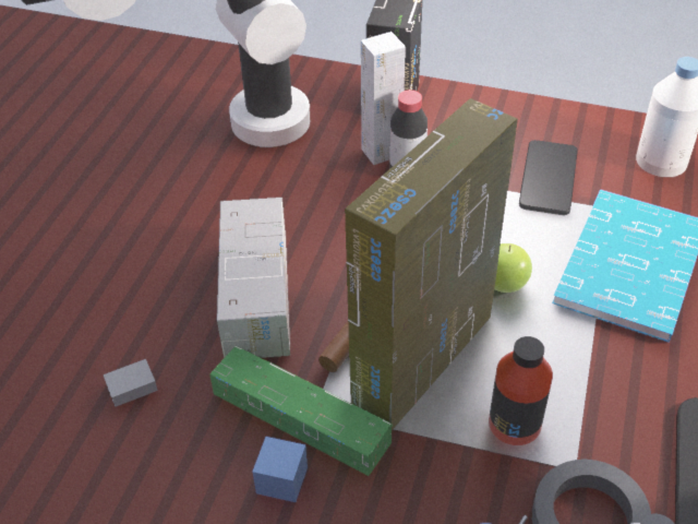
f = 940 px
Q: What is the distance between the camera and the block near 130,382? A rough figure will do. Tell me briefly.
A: Maybe 1.03 m.
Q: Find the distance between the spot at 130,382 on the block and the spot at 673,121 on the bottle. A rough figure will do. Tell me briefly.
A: Roughly 0.75 m in a straight line.
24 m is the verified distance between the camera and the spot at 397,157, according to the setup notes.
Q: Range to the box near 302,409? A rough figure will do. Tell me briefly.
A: Approximately 0.97 m.
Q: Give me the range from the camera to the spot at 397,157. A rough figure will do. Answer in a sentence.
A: It looks closer to 1.25 m, so I'd double-check that 24 m.
